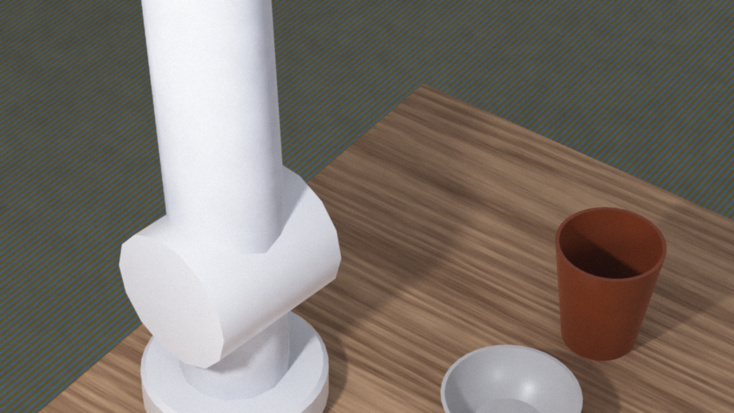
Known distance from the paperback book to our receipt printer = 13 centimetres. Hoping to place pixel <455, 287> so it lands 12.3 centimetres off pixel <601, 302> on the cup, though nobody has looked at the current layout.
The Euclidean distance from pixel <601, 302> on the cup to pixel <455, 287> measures 15.4 centimetres.
